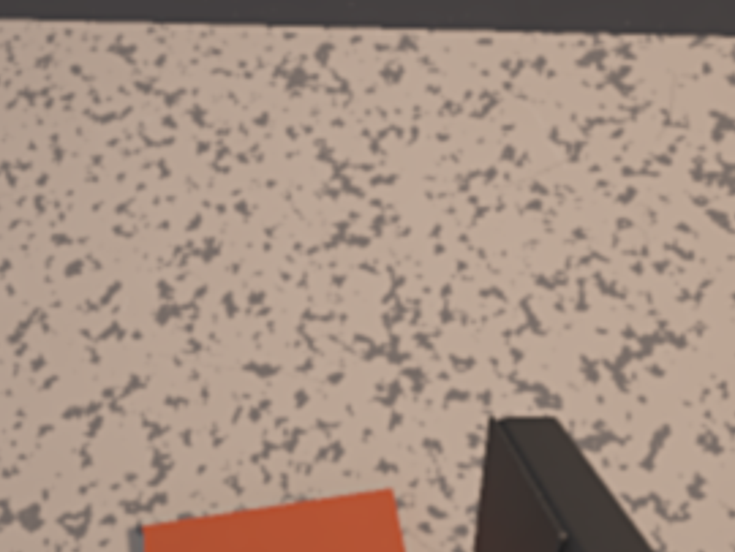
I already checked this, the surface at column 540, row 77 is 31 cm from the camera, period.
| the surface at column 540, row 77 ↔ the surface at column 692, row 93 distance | 4.7 cm. |
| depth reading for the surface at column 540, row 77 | 31 cm. |
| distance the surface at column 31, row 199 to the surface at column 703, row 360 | 21.7 cm. |
